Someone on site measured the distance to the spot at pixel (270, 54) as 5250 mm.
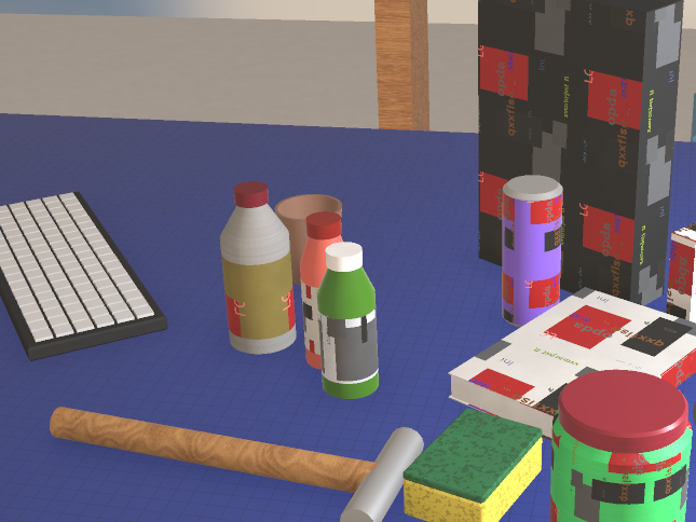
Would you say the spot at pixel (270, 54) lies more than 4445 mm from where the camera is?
yep

